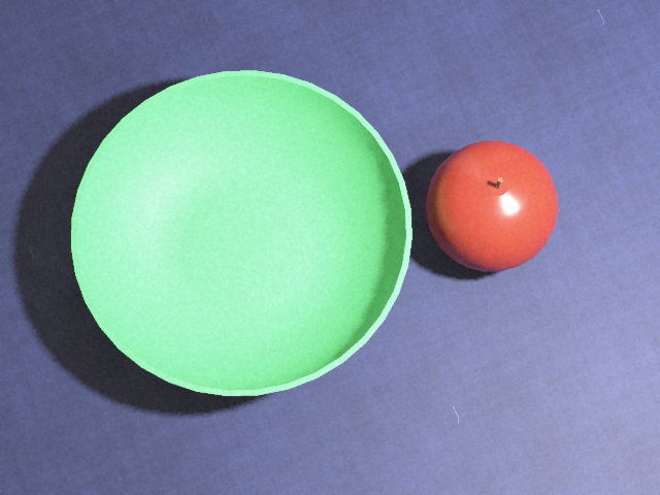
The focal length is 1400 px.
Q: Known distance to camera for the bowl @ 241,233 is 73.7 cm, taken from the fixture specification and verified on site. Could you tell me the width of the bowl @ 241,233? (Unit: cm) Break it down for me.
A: Depth: about 73.7 cm, as given
Opposite edges: (71, 233), (410, 233)
Size in pixels = 410 - 71 = 339 px
True size = depth * size in pixels / focal length = 73.7 * 339 / 1400 = 17.8 cm
